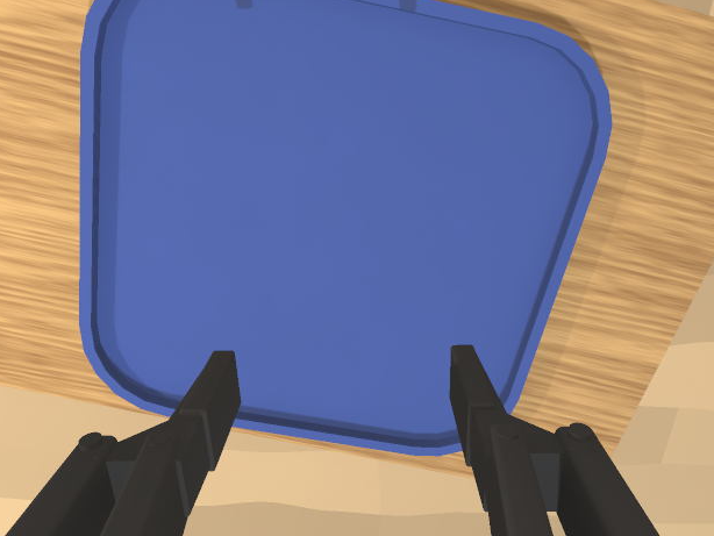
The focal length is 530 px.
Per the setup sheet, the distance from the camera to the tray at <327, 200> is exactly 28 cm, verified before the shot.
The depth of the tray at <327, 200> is 28 cm.
